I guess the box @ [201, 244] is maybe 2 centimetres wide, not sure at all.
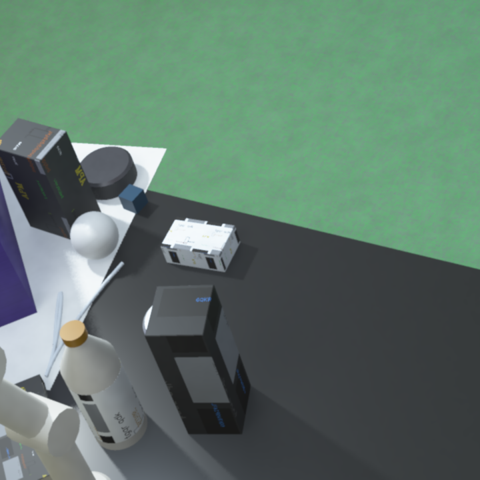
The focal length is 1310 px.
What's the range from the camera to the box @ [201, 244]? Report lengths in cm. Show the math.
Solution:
True size ≈ 6.3 cm
Endpoints: (196, 267), (204, 221)
Size in the image = √((204 - 196)² + (267 - 221)²) = 47 px
Depth = focal length · true size / size in the image = 1310 · 6.3 / 47 = 175.6 cm
